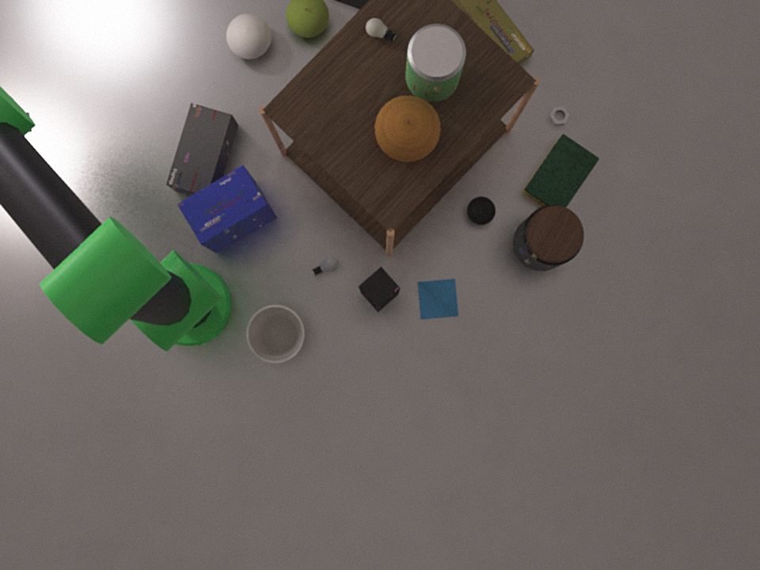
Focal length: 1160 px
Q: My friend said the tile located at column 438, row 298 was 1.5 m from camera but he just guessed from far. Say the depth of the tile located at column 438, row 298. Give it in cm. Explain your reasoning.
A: Real span ~ 5.6 cm
Endpoints: (419, 300), (456, 297)
Span in the image = sqrt((456 - 419)**2 + (300 - 297)**2) = 37 px
Depth = focal length * real span / span in the image = 1160 * 5.6 / 37 = 175.6 cm
